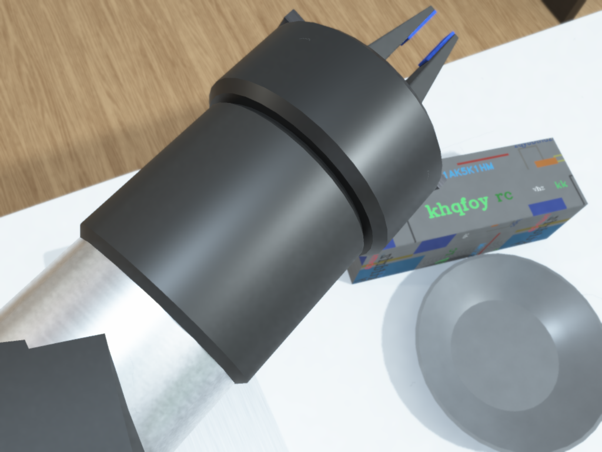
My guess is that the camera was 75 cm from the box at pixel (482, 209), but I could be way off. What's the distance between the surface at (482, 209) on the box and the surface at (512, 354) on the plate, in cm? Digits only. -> 13
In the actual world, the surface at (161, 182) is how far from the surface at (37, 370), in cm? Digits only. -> 6
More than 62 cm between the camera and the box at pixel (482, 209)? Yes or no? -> No
